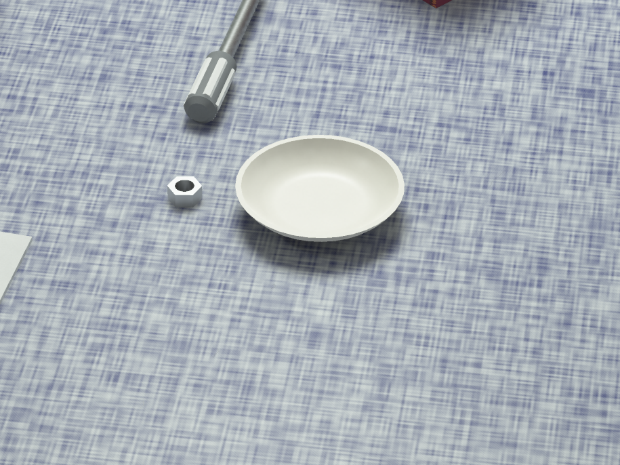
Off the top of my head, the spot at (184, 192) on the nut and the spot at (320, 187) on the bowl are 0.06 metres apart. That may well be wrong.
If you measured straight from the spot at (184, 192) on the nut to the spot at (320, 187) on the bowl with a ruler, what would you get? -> 0.07 metres.
